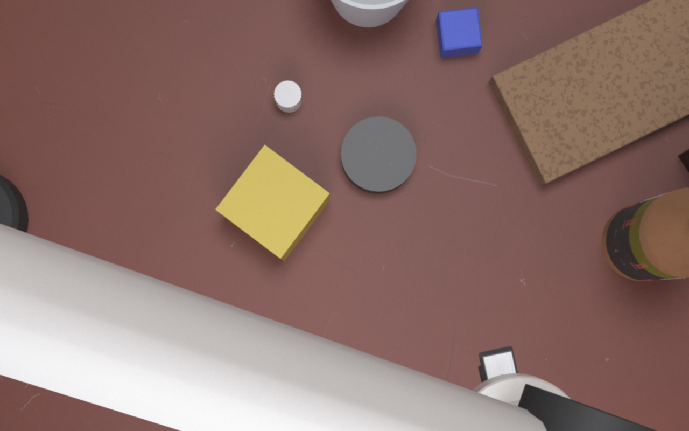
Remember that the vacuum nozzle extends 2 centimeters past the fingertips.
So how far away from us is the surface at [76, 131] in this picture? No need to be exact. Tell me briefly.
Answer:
Depth: 91 centimeters.
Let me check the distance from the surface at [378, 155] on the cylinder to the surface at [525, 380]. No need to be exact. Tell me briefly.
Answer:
The distance is about 33 centimeters.
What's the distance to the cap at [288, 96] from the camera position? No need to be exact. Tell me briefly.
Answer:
The depth is 89 centimeters.
